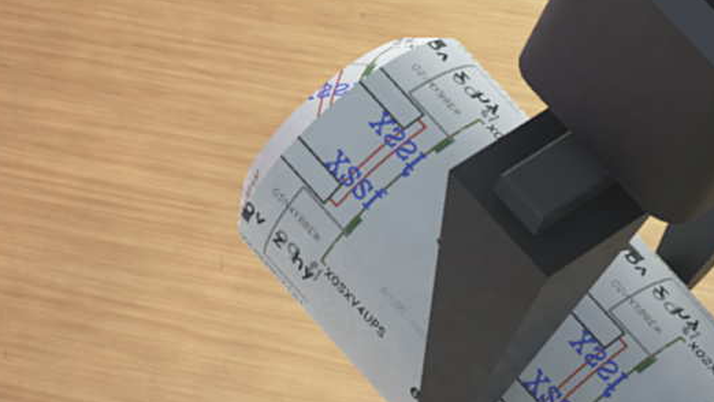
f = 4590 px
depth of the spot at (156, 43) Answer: around 137.2 cm
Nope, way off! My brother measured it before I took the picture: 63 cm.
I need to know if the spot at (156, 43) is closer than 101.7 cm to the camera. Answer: yes
